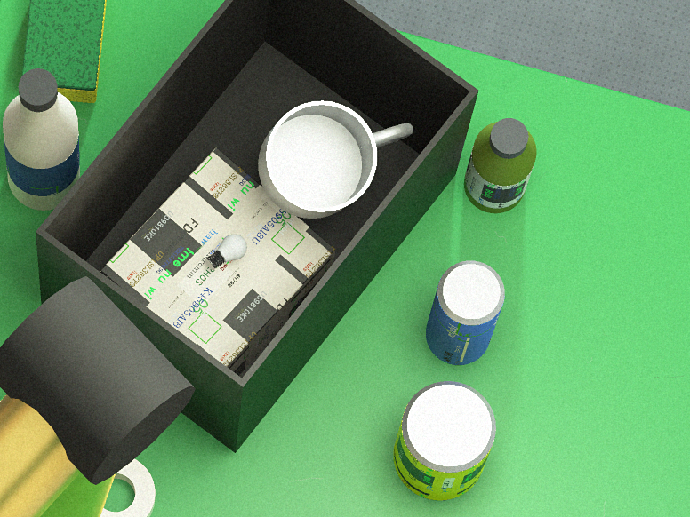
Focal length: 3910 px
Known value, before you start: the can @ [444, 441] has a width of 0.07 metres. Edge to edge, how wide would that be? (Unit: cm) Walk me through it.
Physical size ≈ 7.0 cm, as given
No estimate is needed, so the answer is 7.0 cm.
